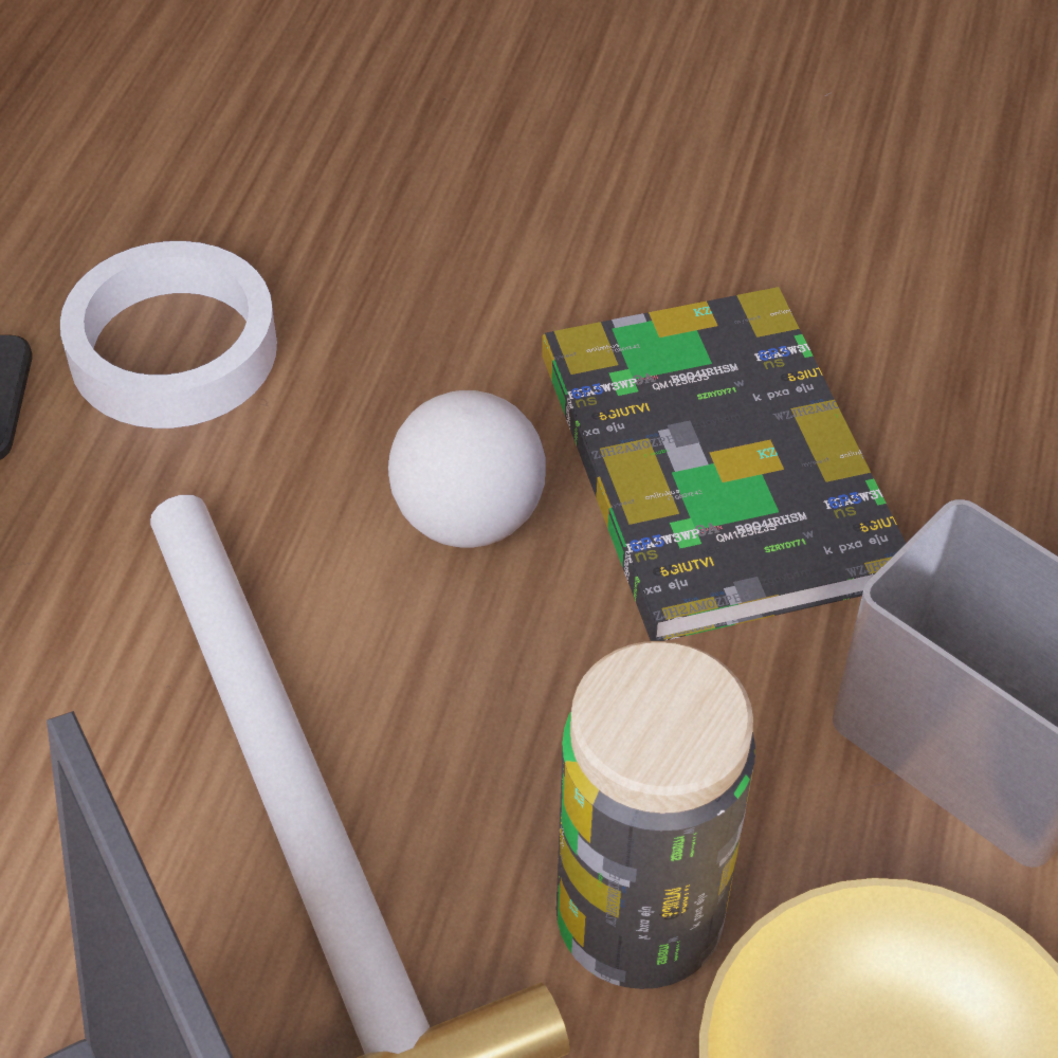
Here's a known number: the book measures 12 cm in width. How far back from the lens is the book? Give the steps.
True span = 12.0 cm (as stated)
Opposite edges: (599, 503), (840, 412)
Span in pixels = sqrt((840 - 599)^2 + (503 - 412)^2) = 258 px
Focal length: about 1920 px
Distance from the camera = focal length * true span / span in pixels = 1920 * 12.0 / 258 = 89.3 cm
